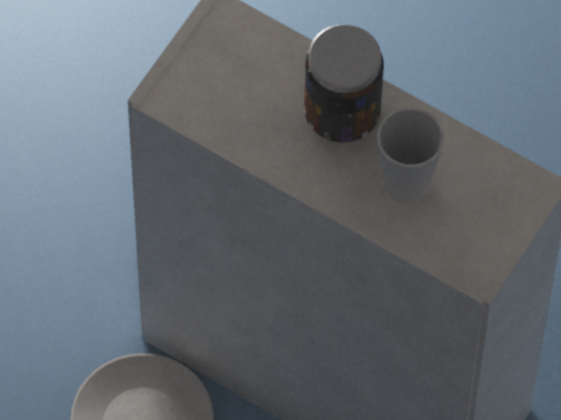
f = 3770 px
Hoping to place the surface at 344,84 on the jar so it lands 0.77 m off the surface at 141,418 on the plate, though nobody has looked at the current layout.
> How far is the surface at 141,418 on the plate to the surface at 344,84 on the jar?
around 0.8 m
